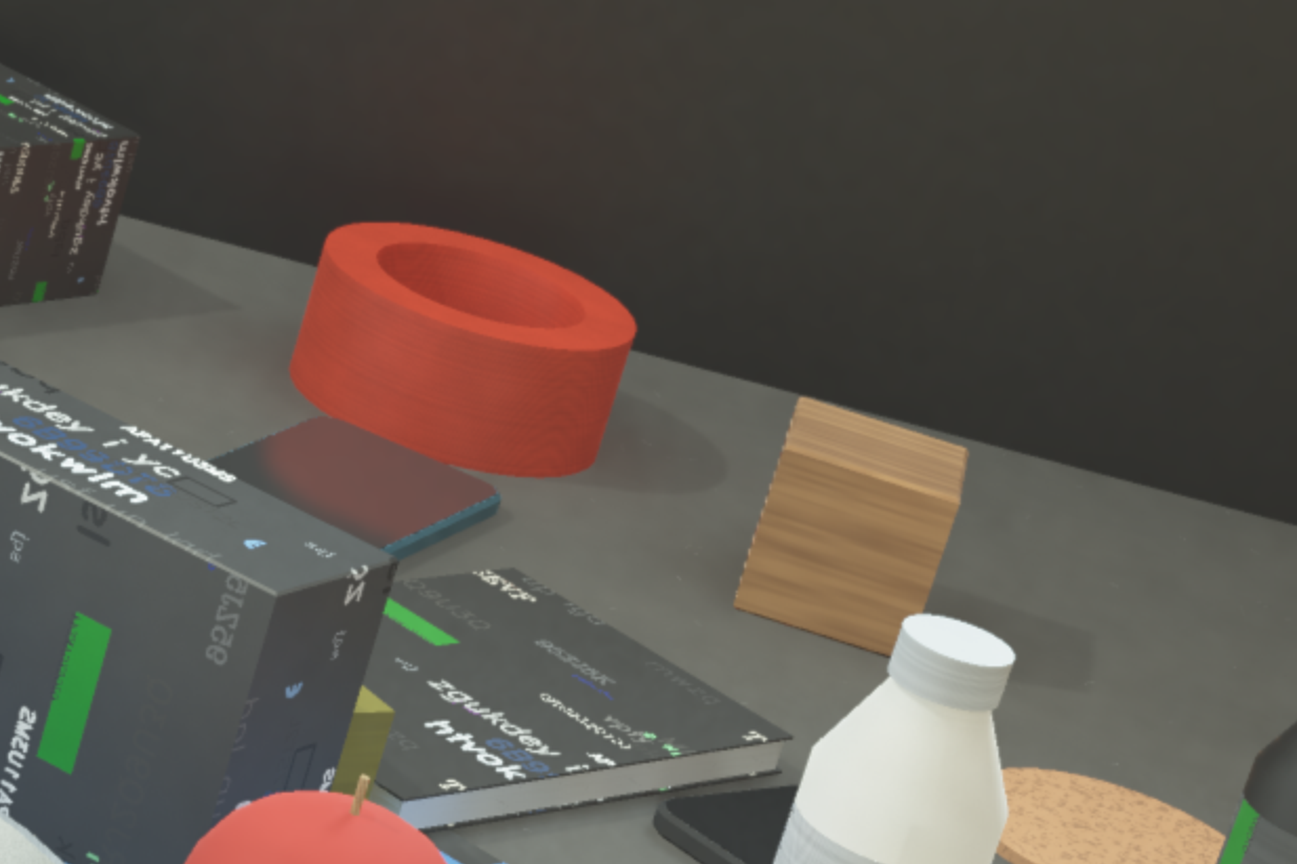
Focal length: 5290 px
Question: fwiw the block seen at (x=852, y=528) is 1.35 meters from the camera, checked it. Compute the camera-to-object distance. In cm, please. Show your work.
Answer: Depth ≈ 135.0 cm (from the question)
There's nothing to calculate: the depth is 135.0 cm.
